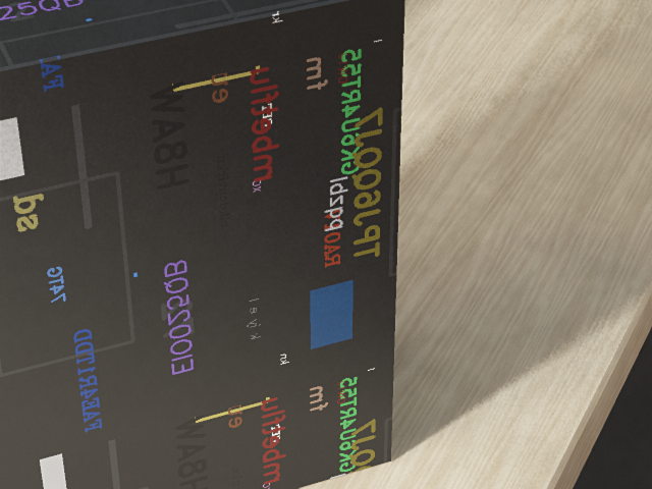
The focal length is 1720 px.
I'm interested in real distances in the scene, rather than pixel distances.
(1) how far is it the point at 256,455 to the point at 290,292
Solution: Around 7.1 cm
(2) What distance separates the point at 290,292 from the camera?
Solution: Around 56.6 cm
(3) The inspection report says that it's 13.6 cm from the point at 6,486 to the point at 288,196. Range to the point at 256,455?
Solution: Around 60.4 cm
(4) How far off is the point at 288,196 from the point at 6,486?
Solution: 13.6 cm
